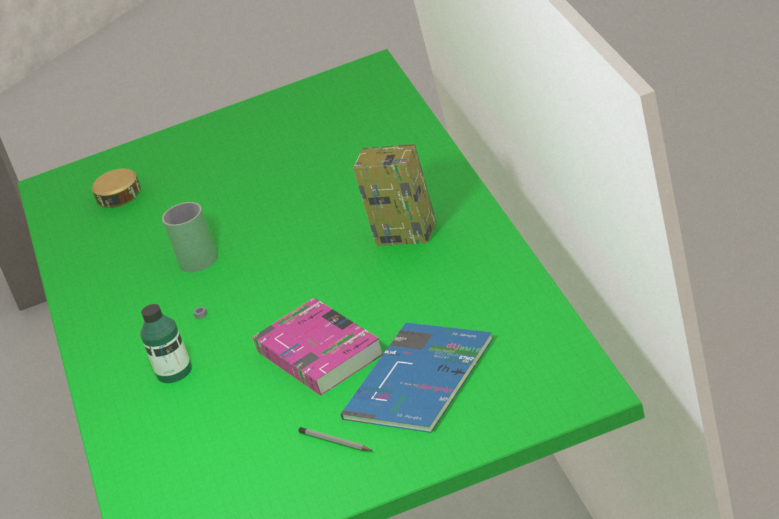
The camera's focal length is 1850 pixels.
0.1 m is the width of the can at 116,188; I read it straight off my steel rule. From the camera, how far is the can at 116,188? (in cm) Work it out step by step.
Actual span = 10.0 cm (from the question)
Endpoints: (94, 196), (137, 180)
Span in pixels = √((137 - 94)² + (196 - 180)²) = 46 px
Distance from the camera = focal length · actual span / span in pixels = 1850 · 10.0 / 46 = 402.2 cm
